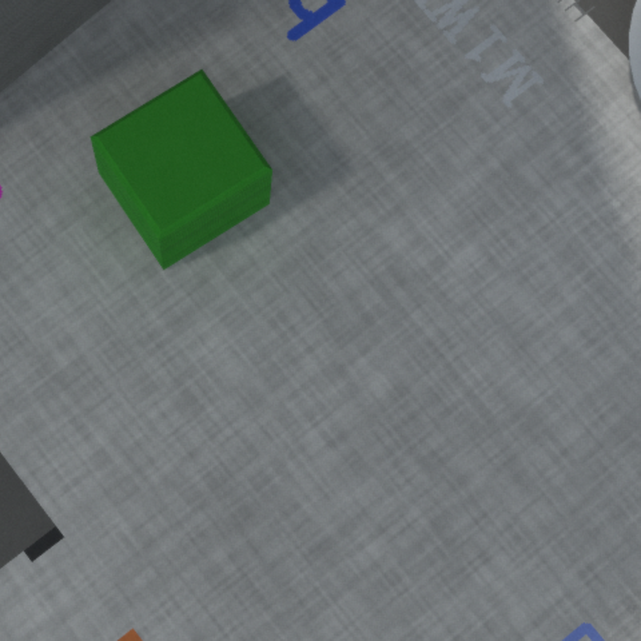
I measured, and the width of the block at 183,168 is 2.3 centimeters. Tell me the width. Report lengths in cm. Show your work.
Physical span ≈ 2.3 cm (from the question)
There's nothing to calculate: the width is 2.3 cm.
